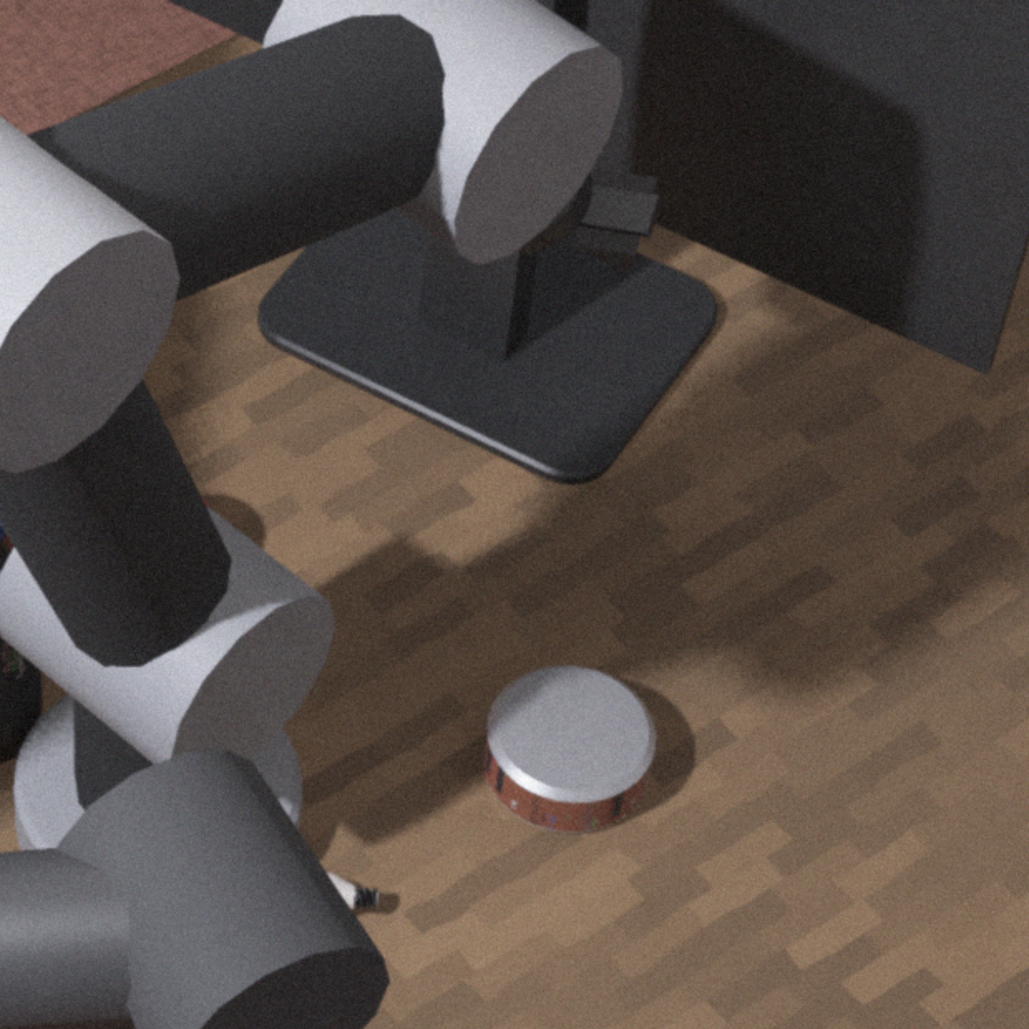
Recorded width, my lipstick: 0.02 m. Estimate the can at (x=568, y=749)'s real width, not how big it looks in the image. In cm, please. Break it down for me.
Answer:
Distance from the camera ≈ 188.4 cm
Opposite edges: (487, 732), (651, 765)
Span in the image = sqrt((651 - 487)^2 + (765 - 732)^2) = 167 px
Focal length ≈ 3760 px
Real span = distance from the camera * span in the image / focal length = 188.4 * 167 / 3760 = 8.4 cm
